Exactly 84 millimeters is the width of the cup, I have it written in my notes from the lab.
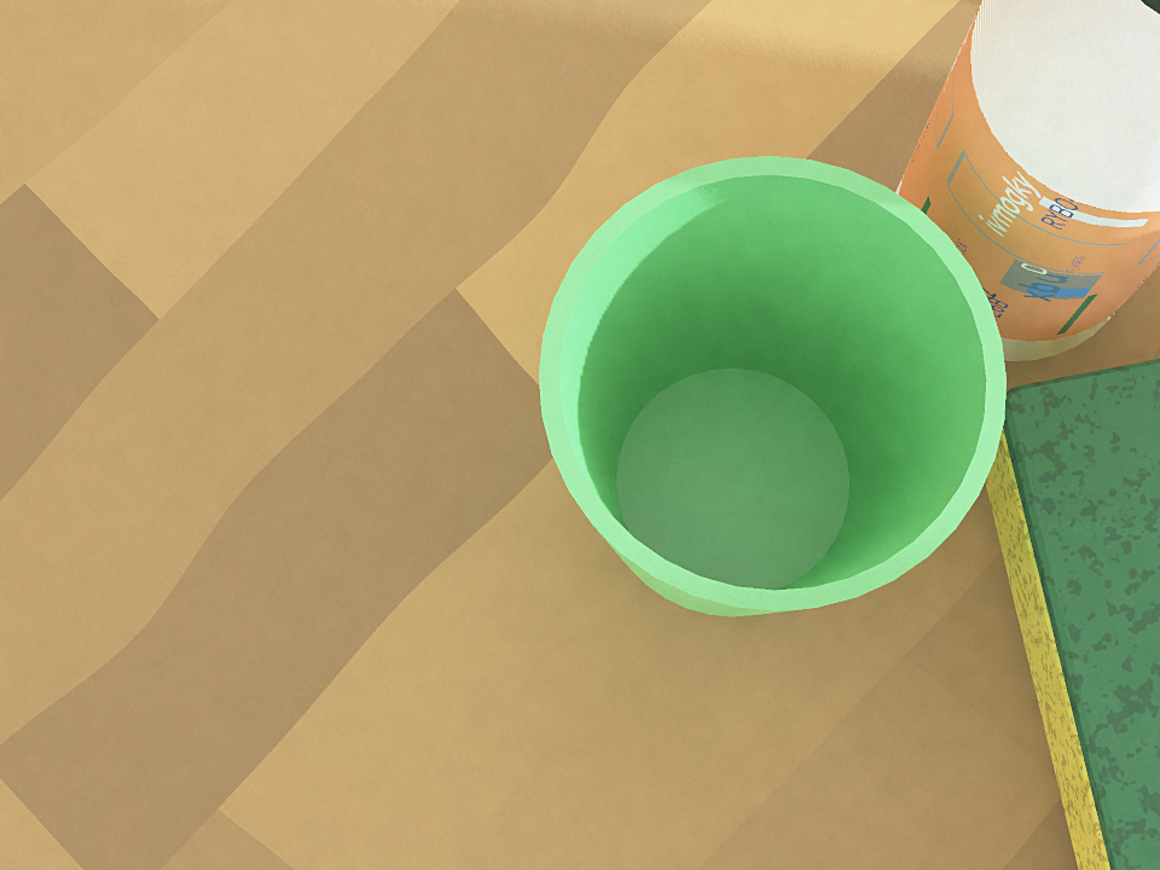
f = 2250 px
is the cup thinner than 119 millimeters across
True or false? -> True.
